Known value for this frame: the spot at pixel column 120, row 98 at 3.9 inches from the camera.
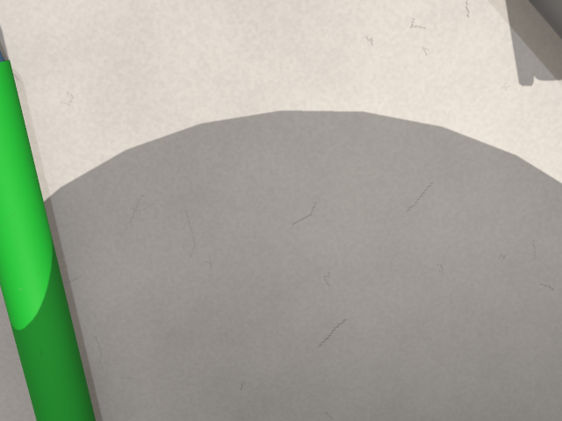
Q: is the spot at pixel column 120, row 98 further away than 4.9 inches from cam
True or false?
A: False
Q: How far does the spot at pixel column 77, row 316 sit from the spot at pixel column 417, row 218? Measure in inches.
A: 2.3
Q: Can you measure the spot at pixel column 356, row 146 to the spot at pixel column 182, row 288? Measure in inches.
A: 1.4
